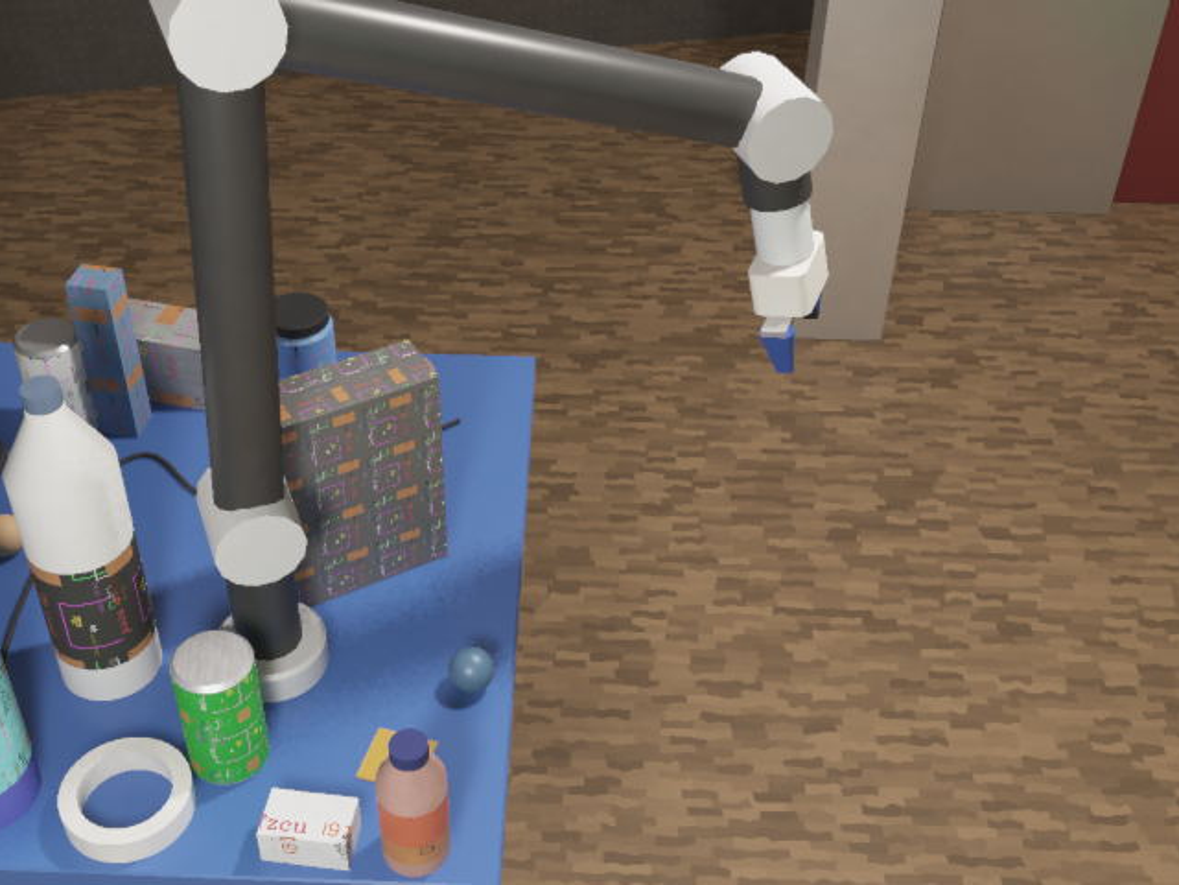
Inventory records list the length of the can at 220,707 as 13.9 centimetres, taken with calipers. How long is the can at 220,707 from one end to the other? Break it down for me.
Physical span: about 13.9 cm, as given
So the length is 13.9 cm.
